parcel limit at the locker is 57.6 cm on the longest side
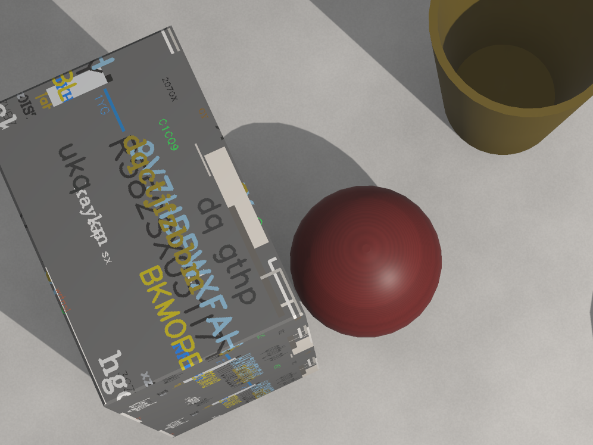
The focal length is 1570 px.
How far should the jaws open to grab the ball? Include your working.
Depth ≈ 57.4 cm
Opposite edges: (290, 261), (441, 261)
Size in the image = 441 - 290 = 151 px
True size = depth · size in the image / focal length = 57.4 · 151 / 1570 = 5.5 cm
